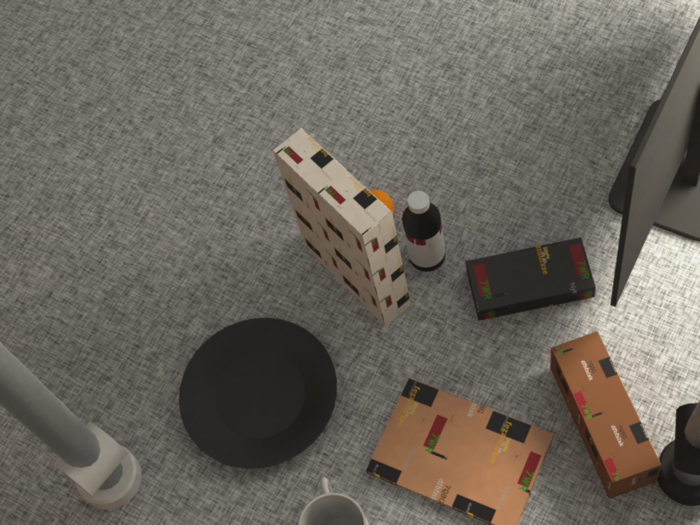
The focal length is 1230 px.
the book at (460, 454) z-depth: 1.71 m
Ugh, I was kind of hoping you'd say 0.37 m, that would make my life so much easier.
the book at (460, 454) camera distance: 1.71 m
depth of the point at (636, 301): 1.8 m
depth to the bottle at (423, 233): 1.76 m
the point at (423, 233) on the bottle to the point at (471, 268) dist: 0.11 m
